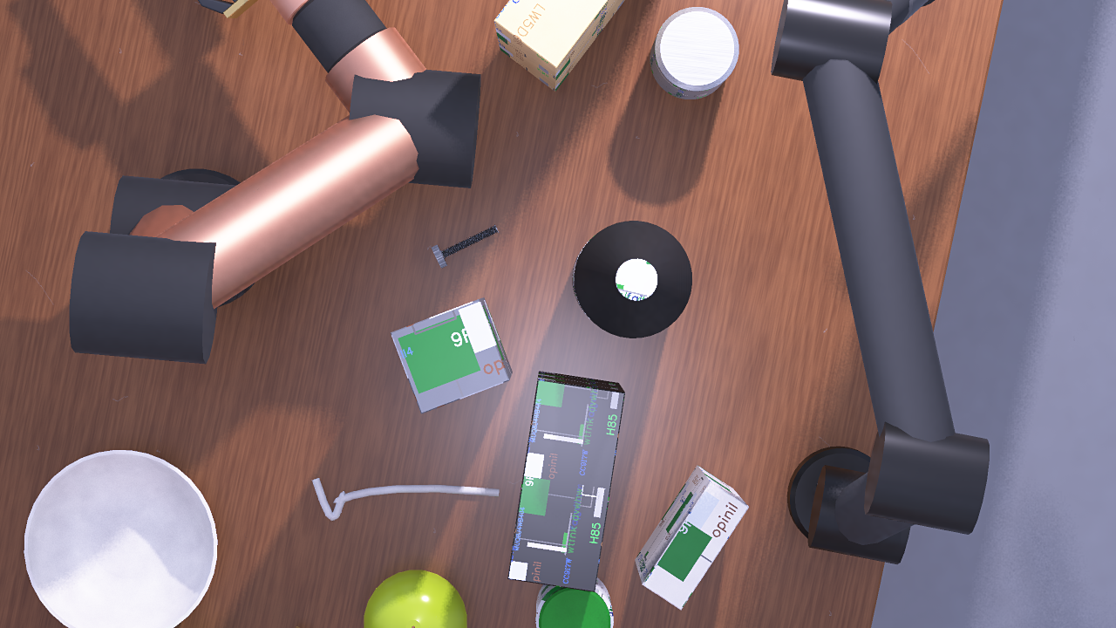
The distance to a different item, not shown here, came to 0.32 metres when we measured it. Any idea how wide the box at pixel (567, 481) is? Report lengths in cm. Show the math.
Distance from the camera ≈ 222.5 cm
Edge pixels: (523, 474), (610, 488)
Span in pixels = sqrt((610 - 523)^2 + (488 - 474)^2) = 88 px
Focal length ≈ 2940 px
Real span = distance from the camera * span in pixels / focal length = 222.5 * 88 / 2940 = 6.7 cm
